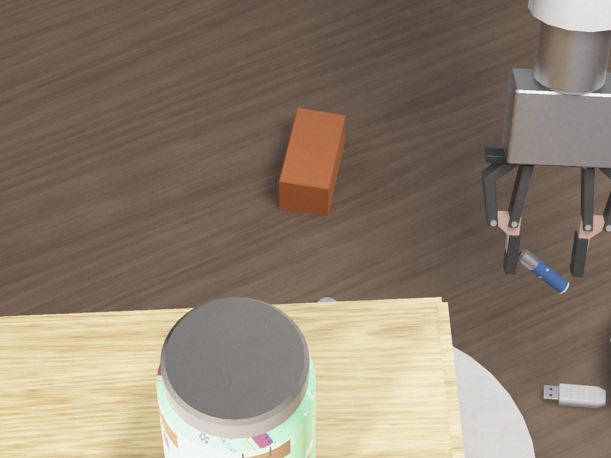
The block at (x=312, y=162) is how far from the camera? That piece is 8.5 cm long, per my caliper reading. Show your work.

Real size ≈ 8.5 cm (your figure)
Endpoints: (300, 211), (323, 112)
Size in the image = √((323 - 300)² + (211 - 112)²) = 102 px
Focal length ≈ 2060 px
Distance from the camera = focal length · real size / size in the image = 2060 · 8.5 / 102 = 171.7 cm
